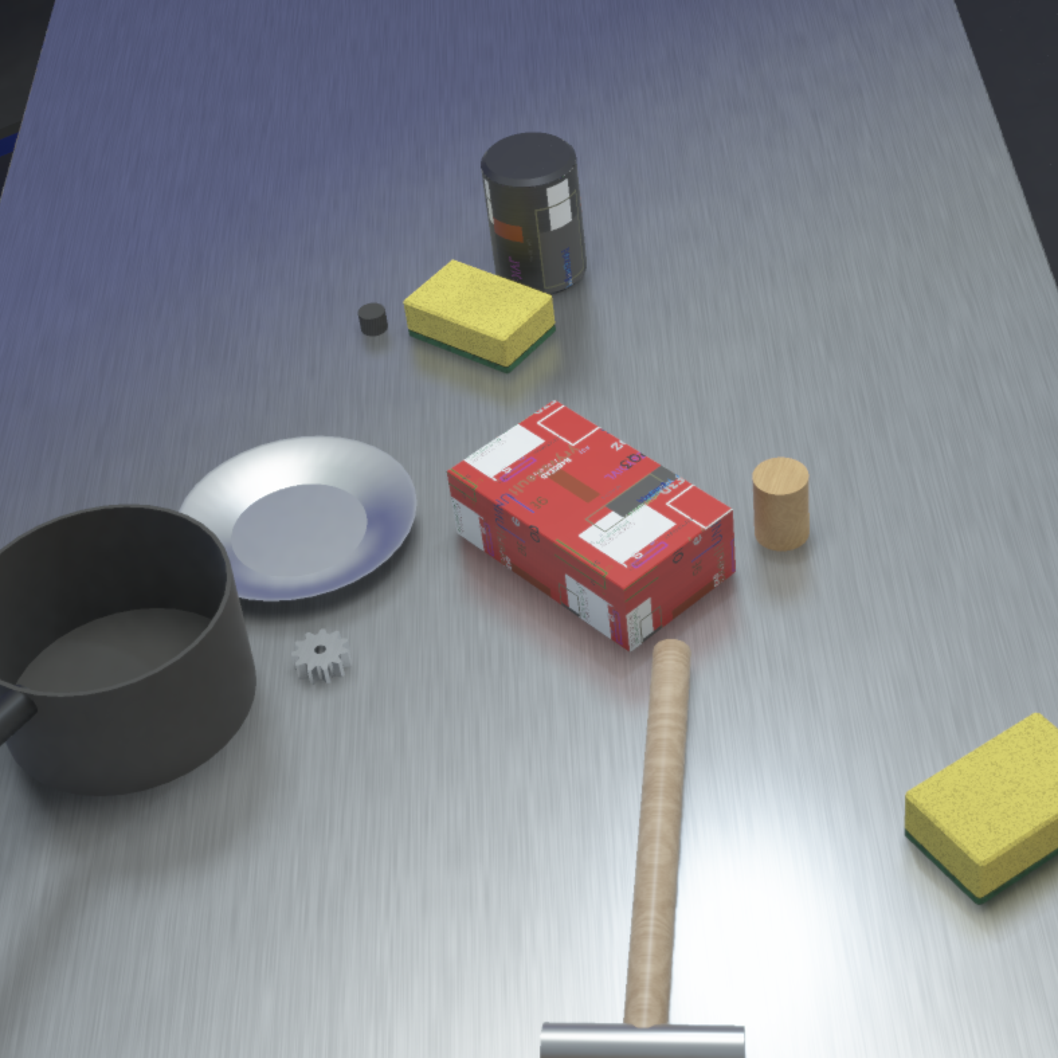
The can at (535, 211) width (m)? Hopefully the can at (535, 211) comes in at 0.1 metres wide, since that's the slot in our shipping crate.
0.07
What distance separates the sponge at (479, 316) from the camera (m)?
1.6
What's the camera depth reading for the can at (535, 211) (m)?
1.61
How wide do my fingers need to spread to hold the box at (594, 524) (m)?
0.12
